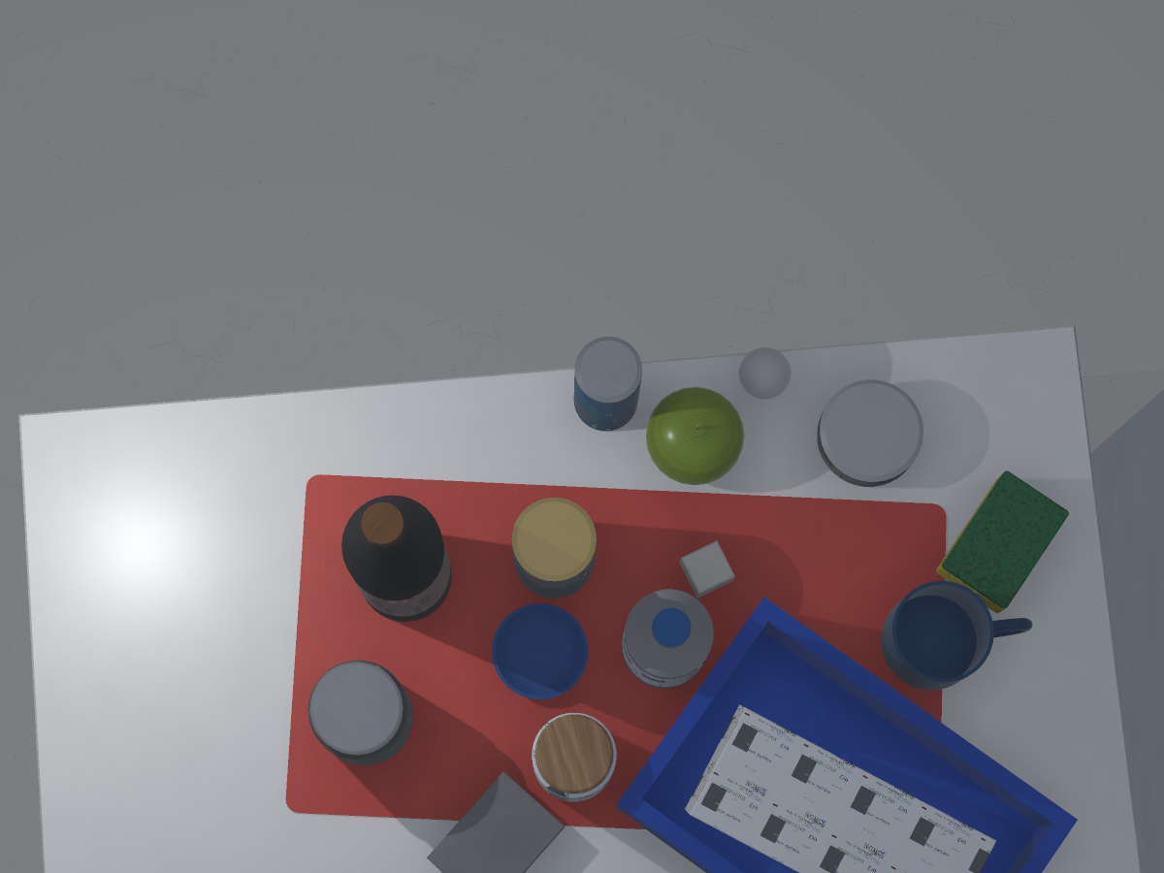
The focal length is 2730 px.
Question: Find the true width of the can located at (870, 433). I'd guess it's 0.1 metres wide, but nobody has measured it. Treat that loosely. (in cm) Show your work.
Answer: Distance from the camera ≈ 223.2 cm
Opposite edges: (825, 406), (914, 460)
Size in pixels = √((914 - 825)² + (460 - 406)²) = 104 px
True size = distance from the camera × size in pixels / focal length = 223.2 × 104 / 2730 = 8.5 cm
